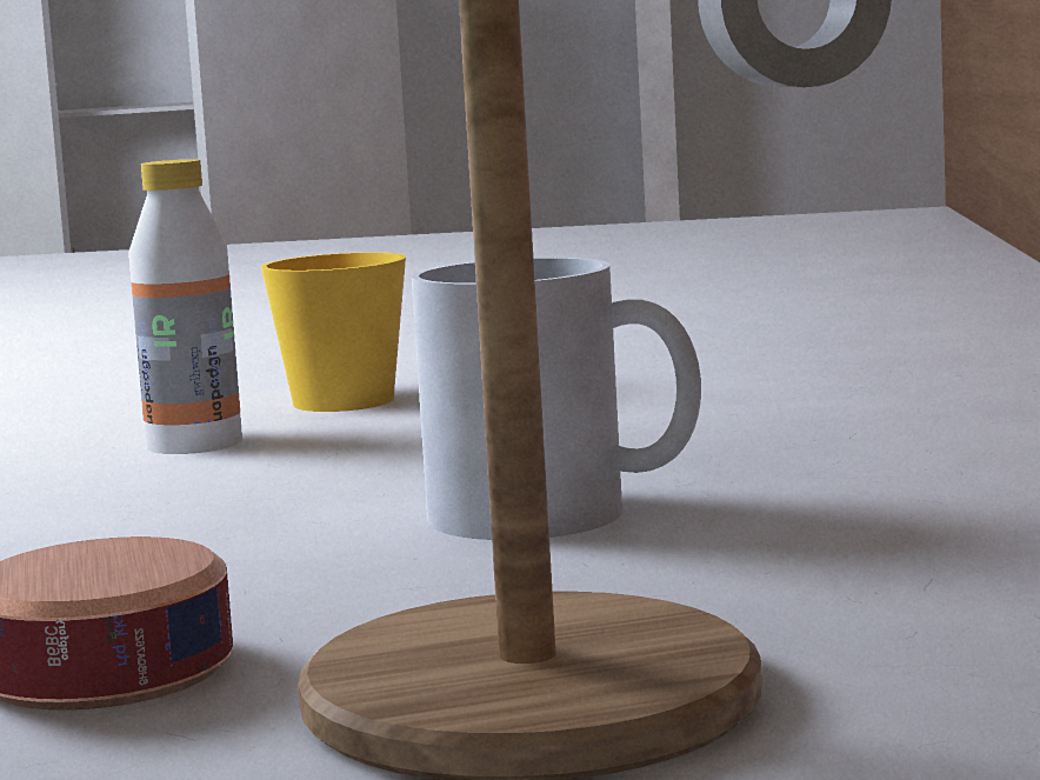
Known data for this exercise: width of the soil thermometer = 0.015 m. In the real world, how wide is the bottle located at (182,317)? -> Approximately 0.048 m.
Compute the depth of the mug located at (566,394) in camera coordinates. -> Approximately 0.772 m.
